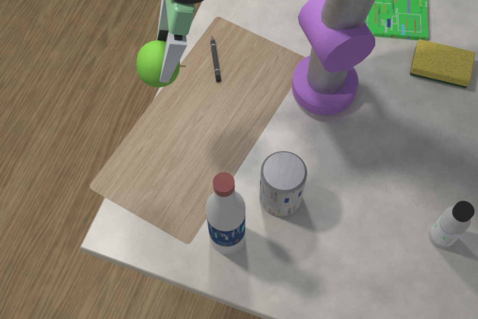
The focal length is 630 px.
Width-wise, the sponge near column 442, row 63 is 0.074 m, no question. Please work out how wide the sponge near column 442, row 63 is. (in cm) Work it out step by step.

Real size ~ 7.4 cm, as given
So the width is 7.4 cm.
